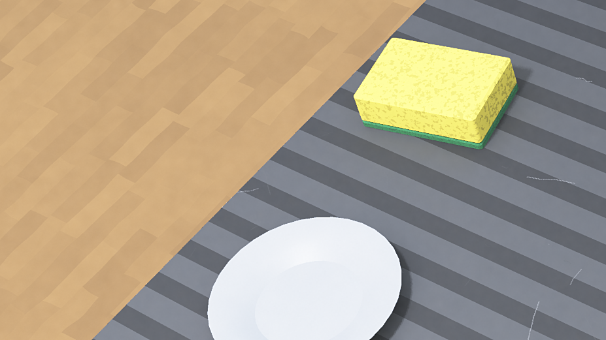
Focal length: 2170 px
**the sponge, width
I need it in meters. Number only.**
0.07

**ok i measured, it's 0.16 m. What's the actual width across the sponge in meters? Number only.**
0.16

